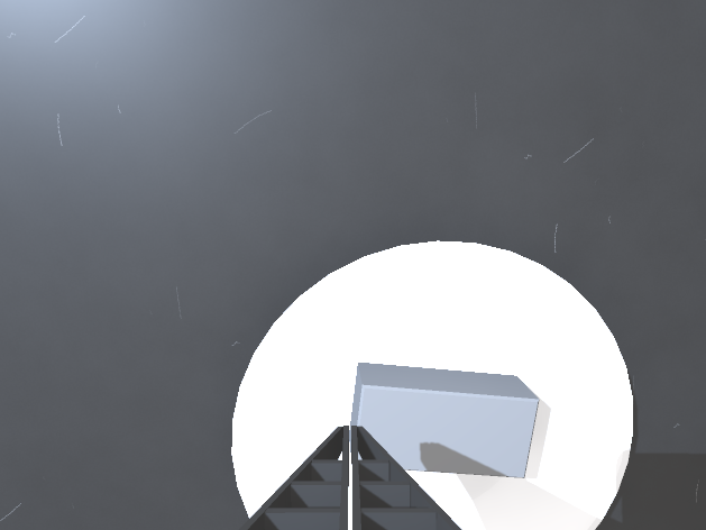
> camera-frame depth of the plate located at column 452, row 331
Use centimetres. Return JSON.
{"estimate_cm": 21.9}
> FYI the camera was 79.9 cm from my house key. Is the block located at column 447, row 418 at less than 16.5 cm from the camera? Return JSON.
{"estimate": false}
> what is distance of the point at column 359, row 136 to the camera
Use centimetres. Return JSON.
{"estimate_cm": 20.3}
